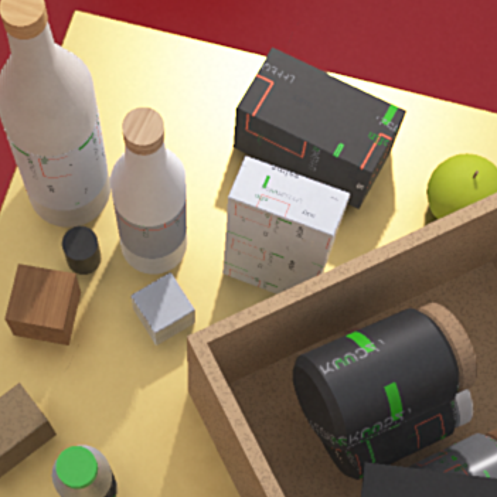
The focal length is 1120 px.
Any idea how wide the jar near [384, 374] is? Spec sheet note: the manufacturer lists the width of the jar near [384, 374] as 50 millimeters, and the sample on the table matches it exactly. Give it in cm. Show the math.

Real span = 5.0 cm (as stated)
So the width is 5.0 cm.
